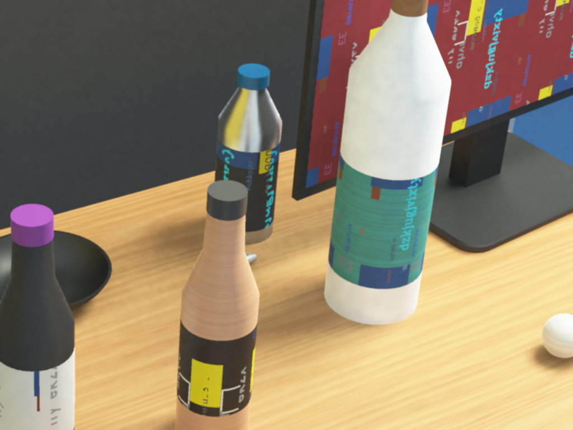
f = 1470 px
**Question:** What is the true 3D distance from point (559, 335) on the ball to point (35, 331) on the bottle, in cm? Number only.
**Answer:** 49.2

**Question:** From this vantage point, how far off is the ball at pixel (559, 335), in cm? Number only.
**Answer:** 130.9

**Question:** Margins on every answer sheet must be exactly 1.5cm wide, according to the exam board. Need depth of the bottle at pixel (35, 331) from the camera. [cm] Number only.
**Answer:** 105.9

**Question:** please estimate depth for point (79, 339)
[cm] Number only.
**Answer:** 129.9

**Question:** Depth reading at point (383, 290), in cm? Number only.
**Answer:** 133.2

